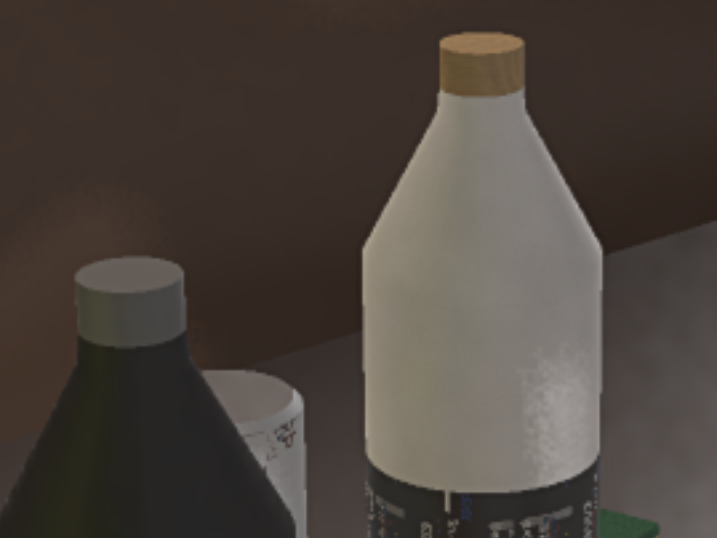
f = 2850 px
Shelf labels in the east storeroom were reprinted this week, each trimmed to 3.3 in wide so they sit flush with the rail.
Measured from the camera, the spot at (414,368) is 40.3 in away.
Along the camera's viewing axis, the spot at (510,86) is 39.9 in out.
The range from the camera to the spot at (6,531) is 31.5 in.
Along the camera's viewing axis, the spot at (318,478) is 56.5 in out.
